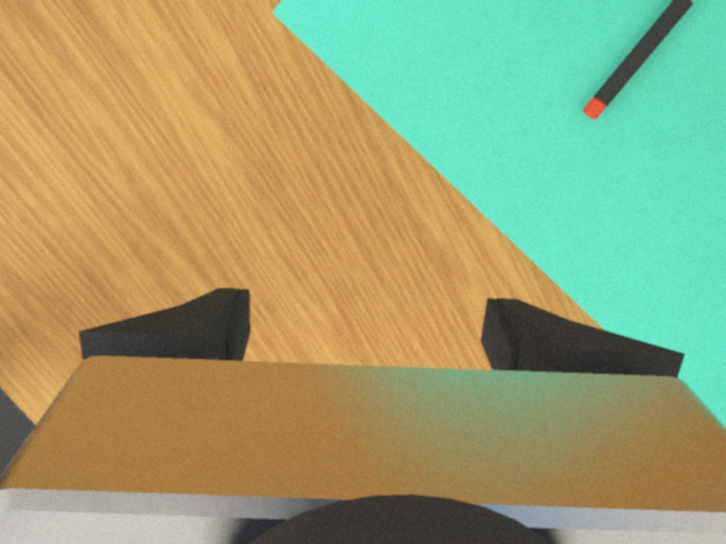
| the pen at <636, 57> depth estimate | 309 millimetres |
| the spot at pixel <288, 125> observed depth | 317 millimetres |
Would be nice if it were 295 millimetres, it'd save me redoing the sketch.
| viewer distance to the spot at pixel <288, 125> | 317 millimetres |
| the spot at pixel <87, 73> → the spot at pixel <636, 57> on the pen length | 266 millimetres |
